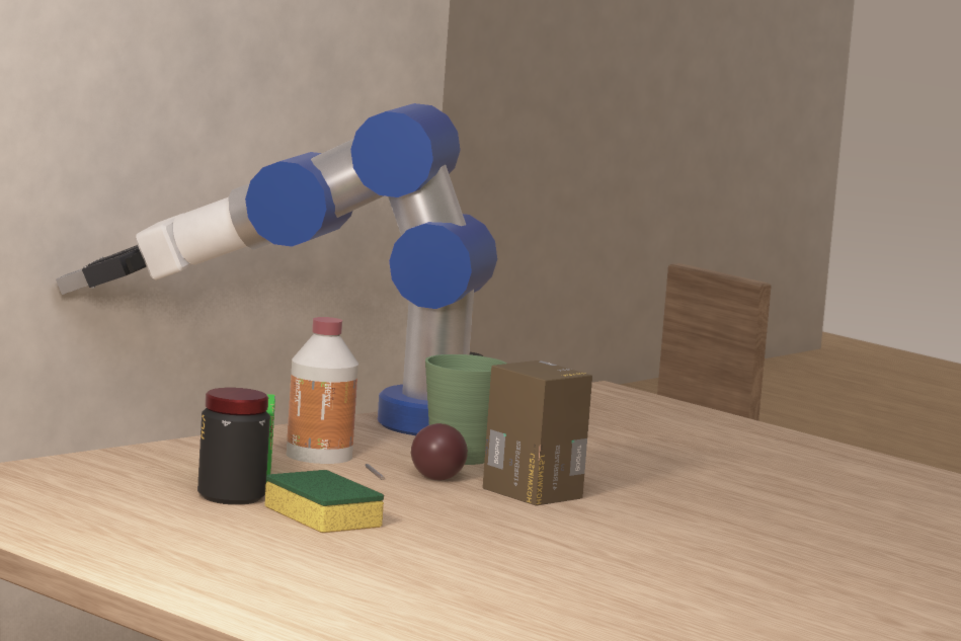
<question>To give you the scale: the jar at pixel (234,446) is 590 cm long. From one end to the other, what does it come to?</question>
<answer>It looks closer to 11 cm, so I'd double-check that 590 cm.</answer>
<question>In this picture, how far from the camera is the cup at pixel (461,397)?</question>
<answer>311 cm</answer>
